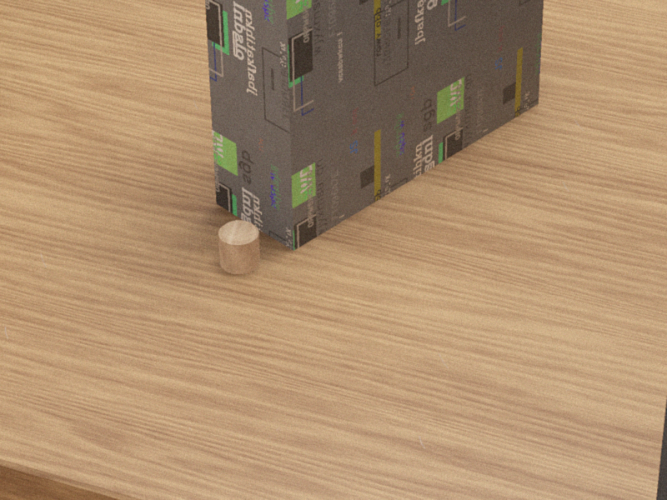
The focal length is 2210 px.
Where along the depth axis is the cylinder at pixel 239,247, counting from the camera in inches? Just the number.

44.5

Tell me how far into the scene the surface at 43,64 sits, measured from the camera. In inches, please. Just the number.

51.5

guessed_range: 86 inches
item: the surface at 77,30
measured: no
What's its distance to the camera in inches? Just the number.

52.7

